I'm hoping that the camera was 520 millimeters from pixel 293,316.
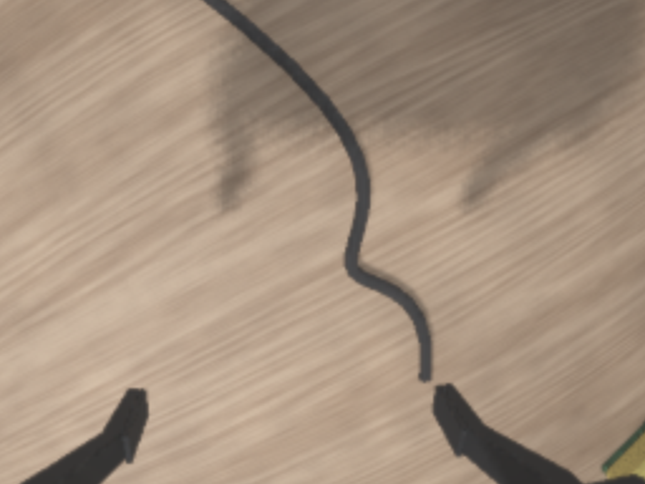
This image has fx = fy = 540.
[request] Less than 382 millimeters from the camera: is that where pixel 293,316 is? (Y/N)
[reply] Y
